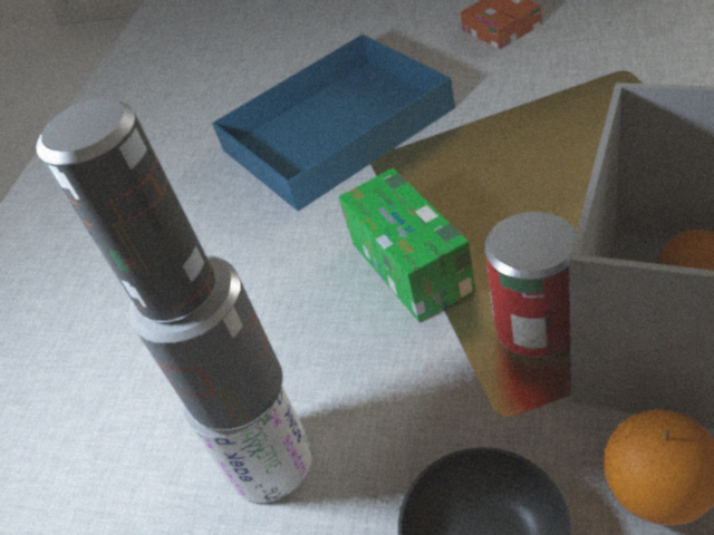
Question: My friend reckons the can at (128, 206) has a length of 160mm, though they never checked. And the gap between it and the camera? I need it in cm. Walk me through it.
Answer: Physical size ≈ 13.7 cm
Edge pixels: (73, 105), (179, 318)
Size in the image = √((179 - 73)² + (318 - 105)²) = 238 px
Focal length ≈ 770 px
Depth = focal length × physical size / size in the image = 770 × 13.7 / 238 = 44.3 cm
